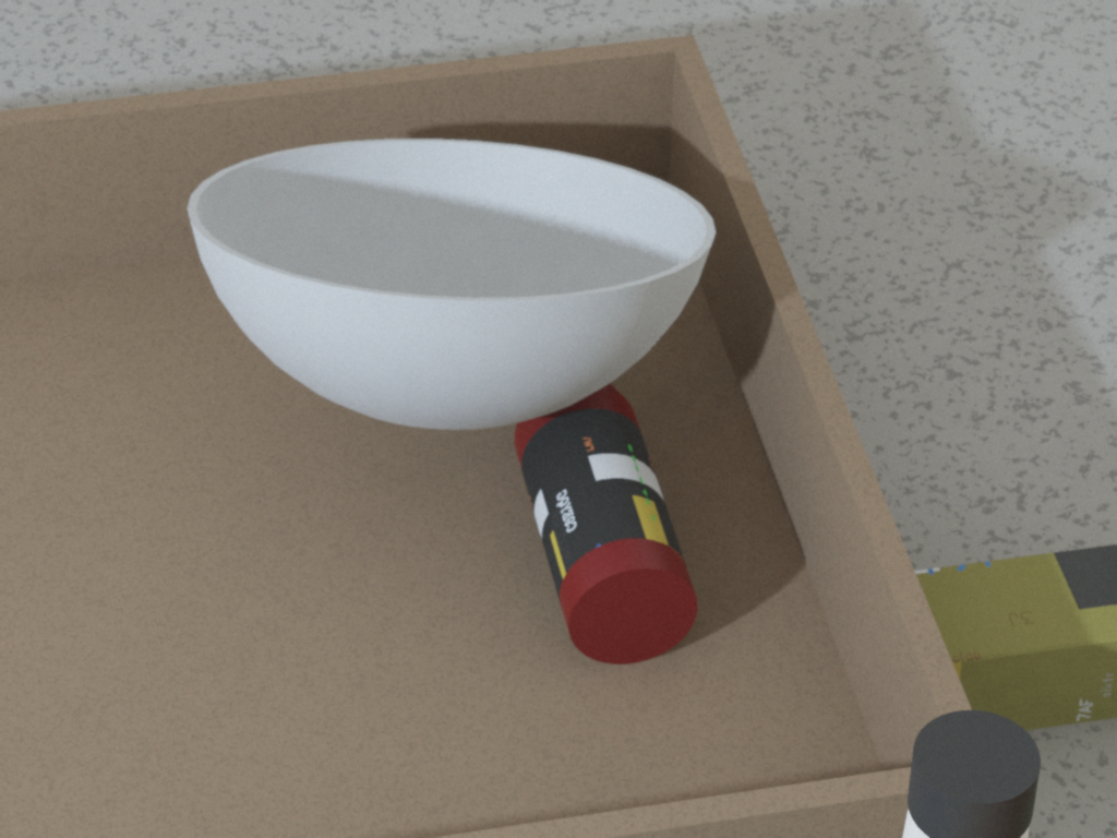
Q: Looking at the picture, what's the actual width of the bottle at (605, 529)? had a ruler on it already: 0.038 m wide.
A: 0.038 m.
